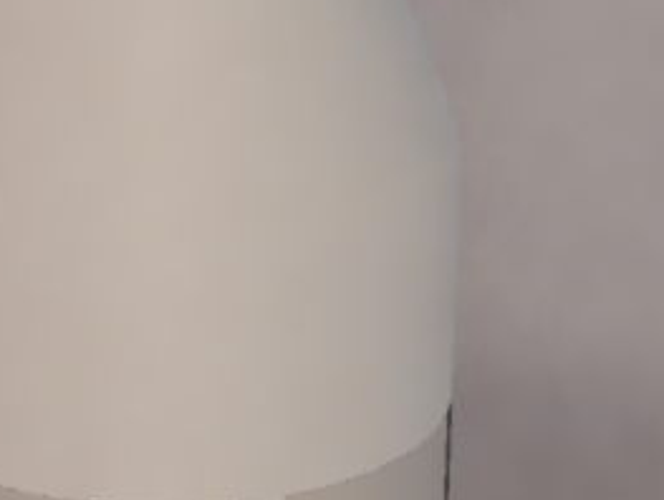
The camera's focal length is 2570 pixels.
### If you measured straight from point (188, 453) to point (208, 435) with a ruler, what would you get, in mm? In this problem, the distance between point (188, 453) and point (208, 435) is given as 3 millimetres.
3 millimetres

